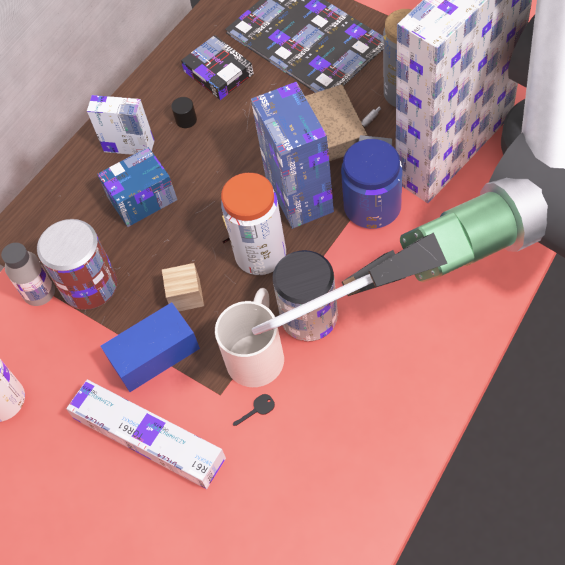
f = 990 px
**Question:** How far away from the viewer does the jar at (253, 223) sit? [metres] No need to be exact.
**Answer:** 1.2

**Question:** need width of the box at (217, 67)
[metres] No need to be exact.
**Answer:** 0.1

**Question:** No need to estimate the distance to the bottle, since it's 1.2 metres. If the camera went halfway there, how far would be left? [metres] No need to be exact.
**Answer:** 0.6

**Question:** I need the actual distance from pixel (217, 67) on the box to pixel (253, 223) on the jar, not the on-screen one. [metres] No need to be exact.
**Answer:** 0.4

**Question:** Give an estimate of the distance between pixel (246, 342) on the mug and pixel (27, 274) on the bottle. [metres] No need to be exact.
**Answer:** 0.3

